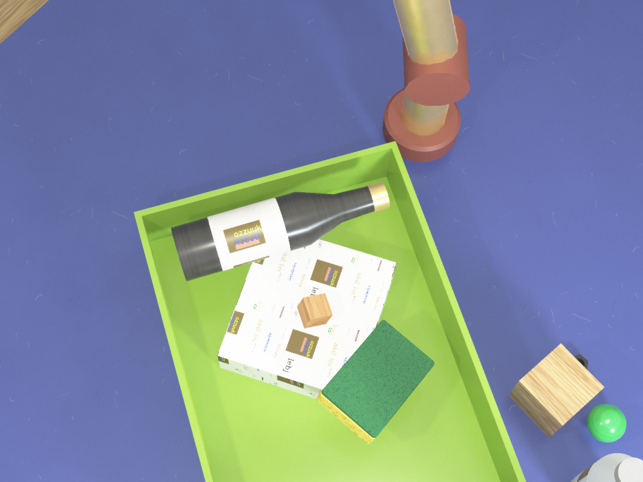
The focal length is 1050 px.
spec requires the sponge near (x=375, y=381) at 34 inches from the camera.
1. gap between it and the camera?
41.9 inches
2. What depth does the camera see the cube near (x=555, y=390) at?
42.8 inches
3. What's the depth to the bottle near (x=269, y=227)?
43.2 inches
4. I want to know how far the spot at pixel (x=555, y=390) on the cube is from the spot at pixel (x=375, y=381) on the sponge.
7.3 inches
